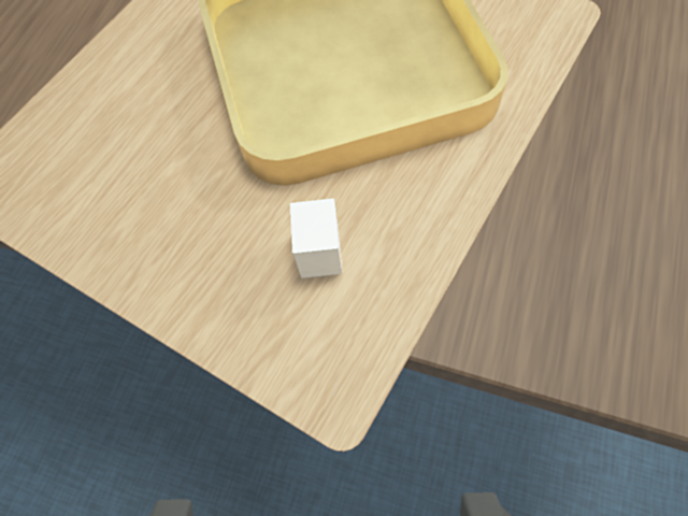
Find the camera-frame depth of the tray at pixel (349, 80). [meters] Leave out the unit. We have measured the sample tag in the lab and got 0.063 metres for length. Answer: 0.461
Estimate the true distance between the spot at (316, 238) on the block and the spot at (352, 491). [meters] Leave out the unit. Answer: 0.776
